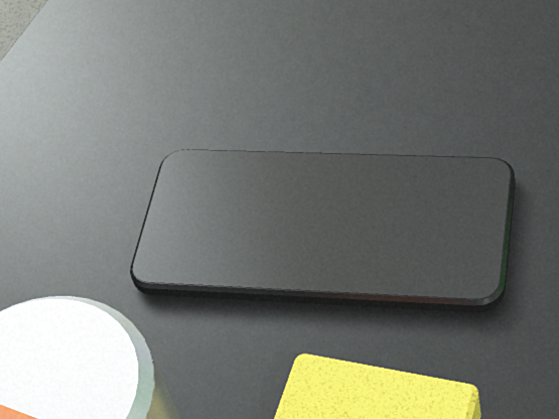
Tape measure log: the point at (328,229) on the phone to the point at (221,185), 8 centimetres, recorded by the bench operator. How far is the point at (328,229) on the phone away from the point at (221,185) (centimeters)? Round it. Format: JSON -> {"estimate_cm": 8}
